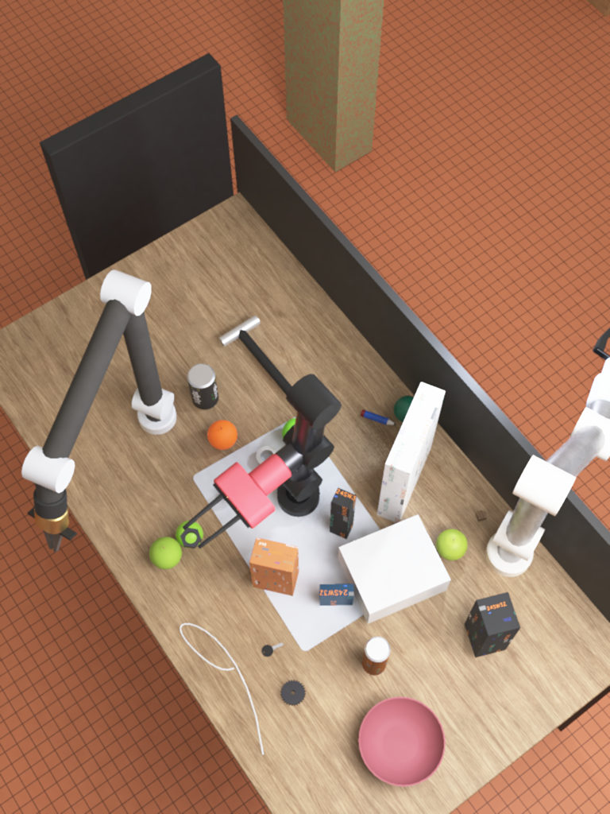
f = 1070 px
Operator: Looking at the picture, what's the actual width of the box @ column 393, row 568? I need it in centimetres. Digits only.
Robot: 20
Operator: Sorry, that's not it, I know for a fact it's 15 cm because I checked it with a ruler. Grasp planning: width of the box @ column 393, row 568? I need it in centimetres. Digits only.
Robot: 15
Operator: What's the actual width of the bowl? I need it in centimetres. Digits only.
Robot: 14
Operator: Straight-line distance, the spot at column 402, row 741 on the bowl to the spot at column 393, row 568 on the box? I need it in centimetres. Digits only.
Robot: 27
